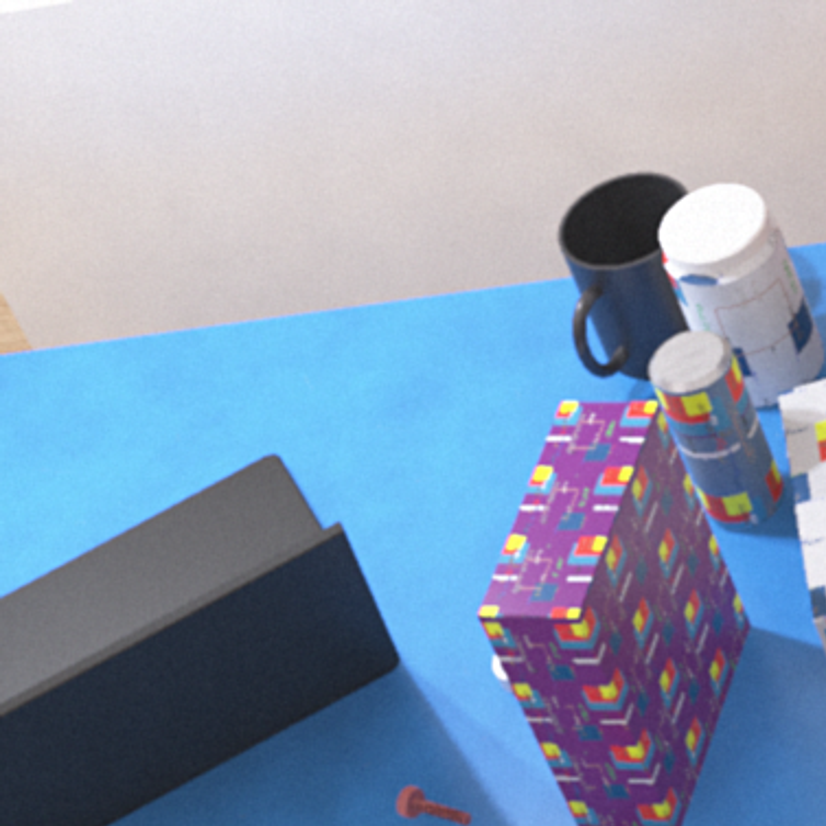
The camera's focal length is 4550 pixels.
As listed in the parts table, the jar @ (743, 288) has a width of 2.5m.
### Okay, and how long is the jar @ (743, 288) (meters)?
It's about 0.15m long.

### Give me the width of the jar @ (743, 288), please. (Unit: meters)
2.5m can't be right. It looks like about 0.07m.

